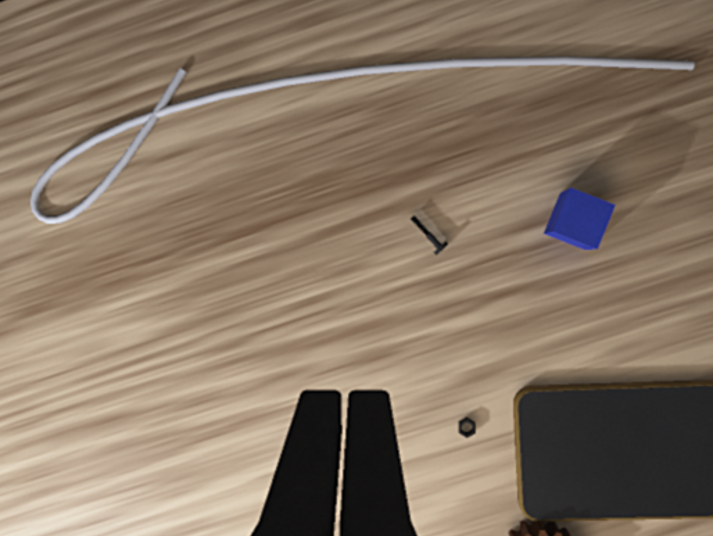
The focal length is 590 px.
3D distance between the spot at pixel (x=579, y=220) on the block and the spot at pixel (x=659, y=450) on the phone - 13.8 centimetres.
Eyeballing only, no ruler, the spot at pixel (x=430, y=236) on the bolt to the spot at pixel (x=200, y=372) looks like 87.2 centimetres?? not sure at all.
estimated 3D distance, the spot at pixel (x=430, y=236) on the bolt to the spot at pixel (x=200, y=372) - 16.1 centimetres.
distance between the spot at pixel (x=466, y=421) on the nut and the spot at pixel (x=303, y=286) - 12.4 centimetres.
